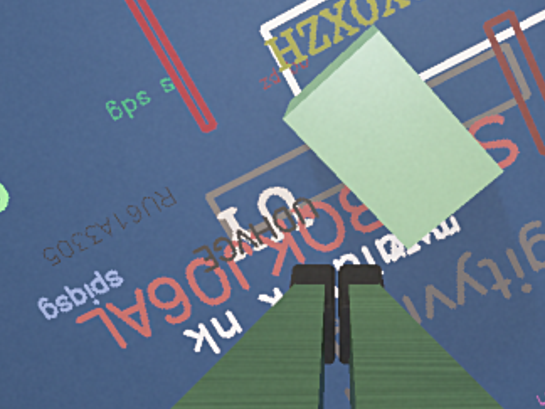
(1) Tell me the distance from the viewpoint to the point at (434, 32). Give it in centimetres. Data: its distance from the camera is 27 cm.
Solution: 27 cm from the camera.
